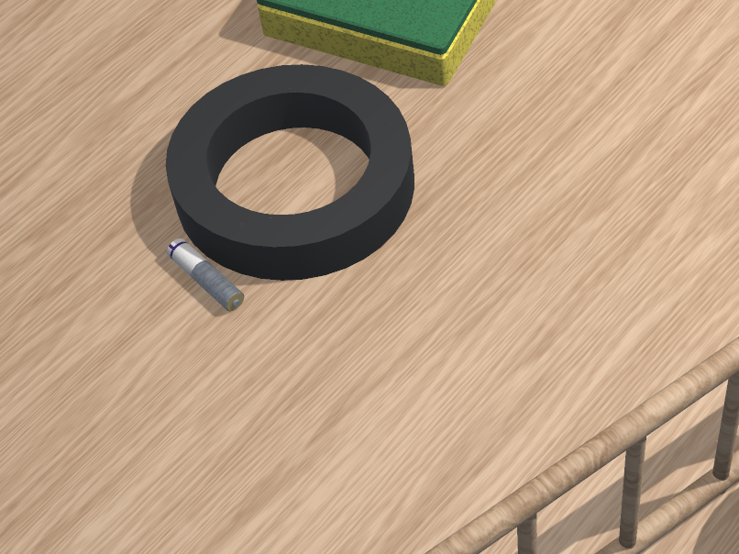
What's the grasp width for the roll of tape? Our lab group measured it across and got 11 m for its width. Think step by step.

11 m can't be right, so I'll go by the picture.
Distance ≈ 72.5 cm
Endpoints: (172, 193), (411, 151)
Size in pixels = √((411 - 172)² + (193 - 151)²) = 243 px
Focal length ≈ 1580 px
True size = distance × size in pixels / focal length = 72.5 × 243 / 1580 = 11.2 cm
